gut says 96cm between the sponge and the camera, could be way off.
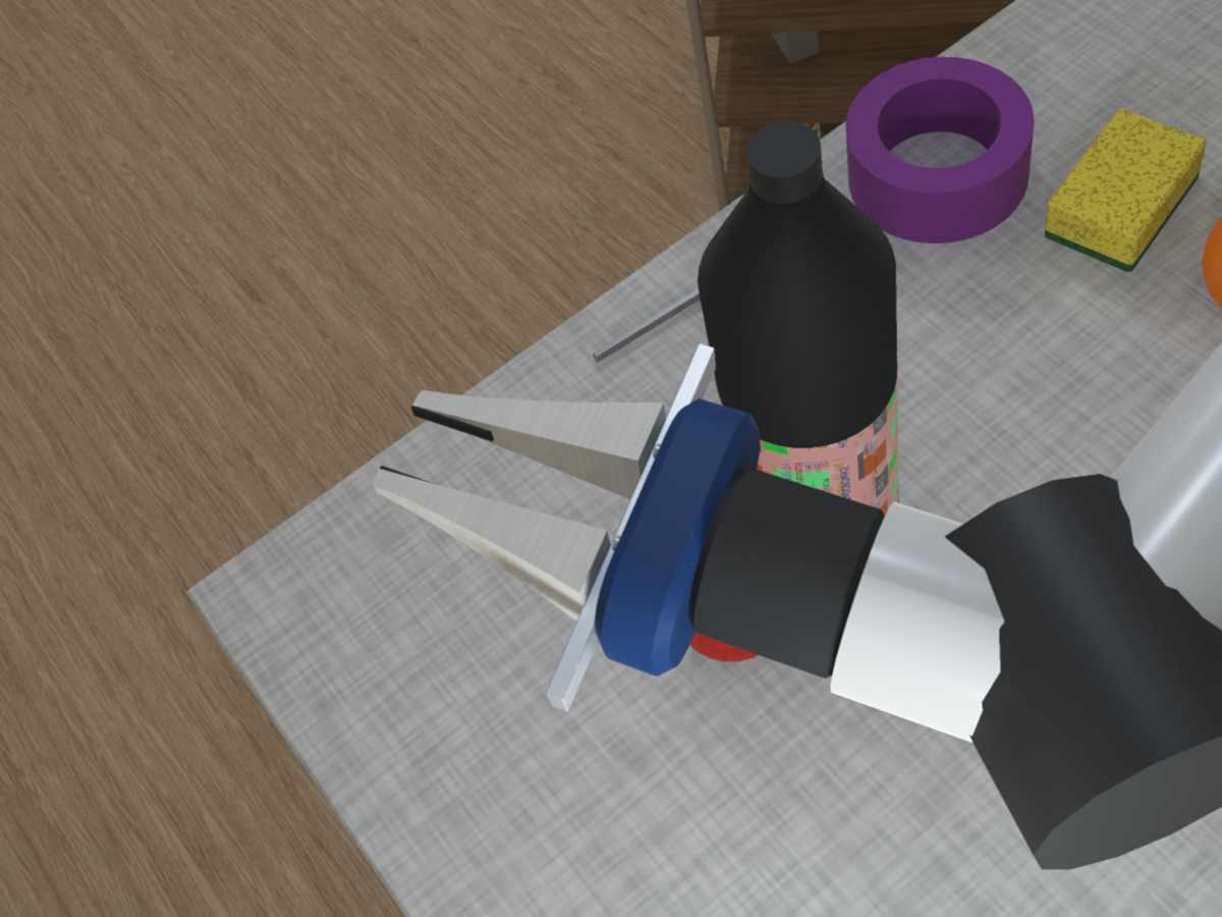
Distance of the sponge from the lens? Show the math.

True size ~ 6.4 cm
Edges: (1081, 157), (1168, 219)
Size in the image = sqrt((1168 - 1081)**2 + (219 - 157)**2) = 107 px
Focal length ~ 1510 px
Distance = focal length * true size / size in the image = 1510 * 6.4 / 107 = 90.3 cm
